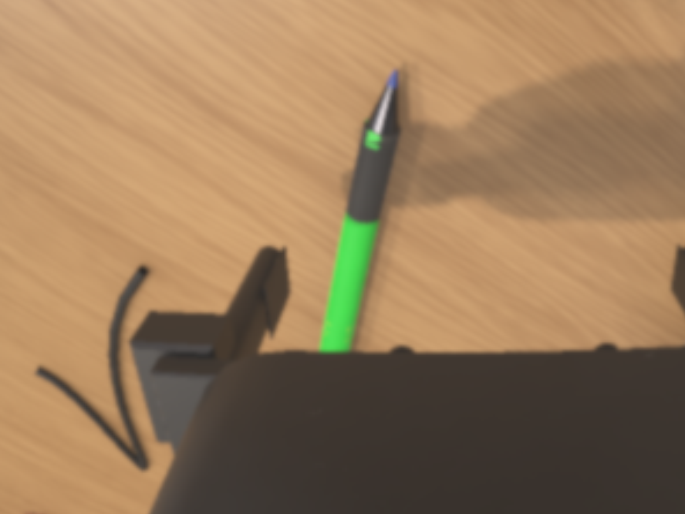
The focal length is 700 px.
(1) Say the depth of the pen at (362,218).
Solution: Approximately 0.205 metres
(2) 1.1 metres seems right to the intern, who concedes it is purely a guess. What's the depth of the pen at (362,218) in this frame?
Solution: Approximately 0.205 metres
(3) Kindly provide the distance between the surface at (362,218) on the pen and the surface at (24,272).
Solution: Approximately 0.144 metres
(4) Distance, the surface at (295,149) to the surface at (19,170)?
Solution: Approximately 0.102 metres
